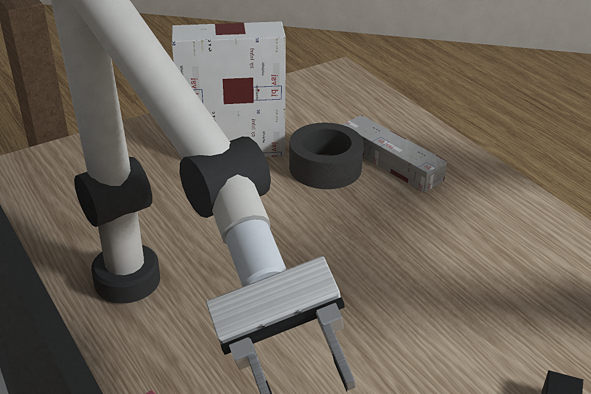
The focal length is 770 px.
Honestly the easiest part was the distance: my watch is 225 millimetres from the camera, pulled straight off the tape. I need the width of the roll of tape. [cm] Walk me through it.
Depth: about 114.9 cm
Endpoints: (289, 156), (362, 156)
Span in the image = 362 - 289 = 73 px
Actual span = depth * span in the image / focal length = 114.9 * 73 / 770 = 10.9 cm
